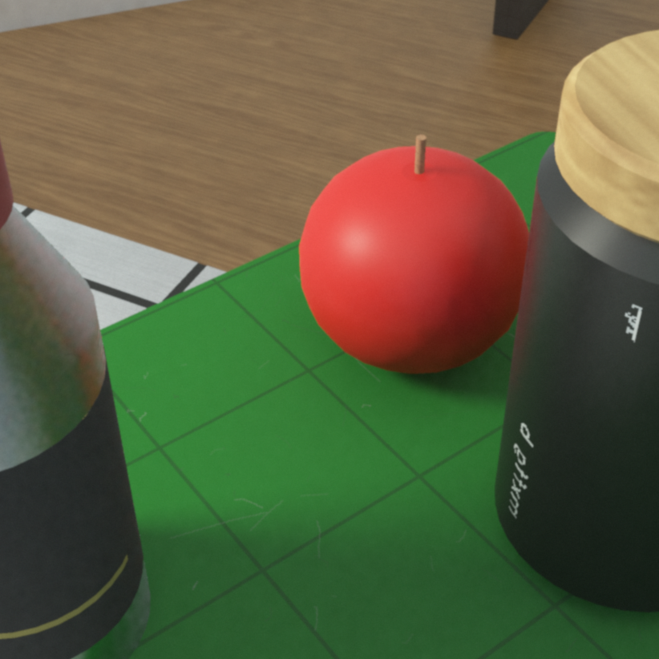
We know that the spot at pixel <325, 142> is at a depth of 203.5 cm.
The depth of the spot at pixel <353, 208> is 27.3 cm.
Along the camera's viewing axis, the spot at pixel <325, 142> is 203.5 cm out.
